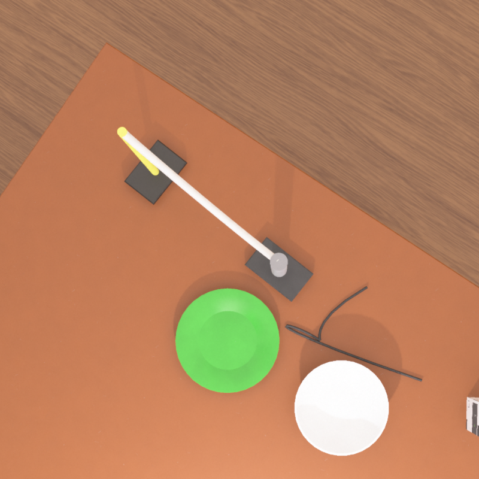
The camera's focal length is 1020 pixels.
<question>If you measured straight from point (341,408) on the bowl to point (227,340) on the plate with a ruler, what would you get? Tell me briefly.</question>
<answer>Around 24 centimetres, point to point.</answer>
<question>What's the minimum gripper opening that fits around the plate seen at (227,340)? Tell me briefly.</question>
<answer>It's about 18 centimetres across.</answer>
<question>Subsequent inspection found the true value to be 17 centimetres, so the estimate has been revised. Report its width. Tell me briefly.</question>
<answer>Based on your figure, 17 centimetres.</answer>
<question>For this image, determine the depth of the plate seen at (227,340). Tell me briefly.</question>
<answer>It's 169 centimetres away.</answer>
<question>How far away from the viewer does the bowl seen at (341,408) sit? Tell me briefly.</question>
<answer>Depth: 168 centimetres.</answer>
